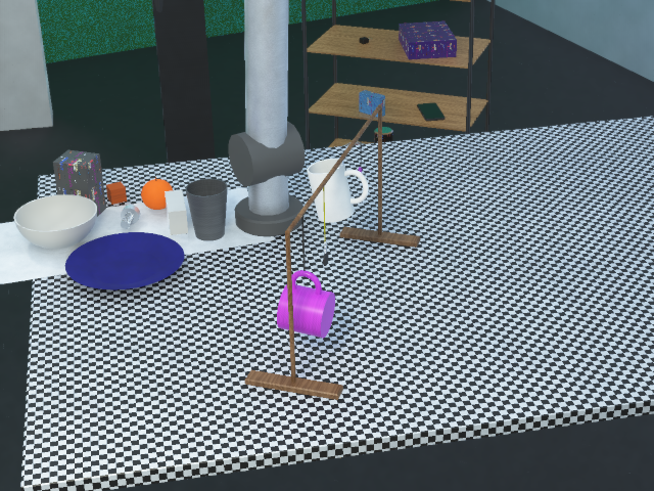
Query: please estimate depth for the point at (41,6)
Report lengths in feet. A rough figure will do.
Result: roughly 19 ft
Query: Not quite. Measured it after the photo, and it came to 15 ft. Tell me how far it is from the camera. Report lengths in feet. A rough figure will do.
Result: 15 ft
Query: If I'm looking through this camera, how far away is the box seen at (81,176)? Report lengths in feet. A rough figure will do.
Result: roughly 6 ft
